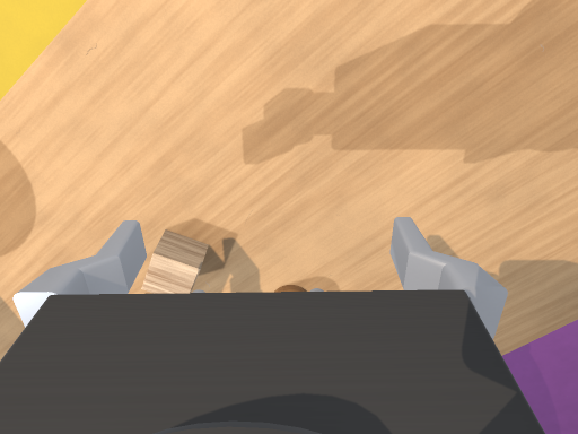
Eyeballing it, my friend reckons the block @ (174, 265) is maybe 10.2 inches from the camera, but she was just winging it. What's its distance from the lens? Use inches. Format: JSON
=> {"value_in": 8.8}
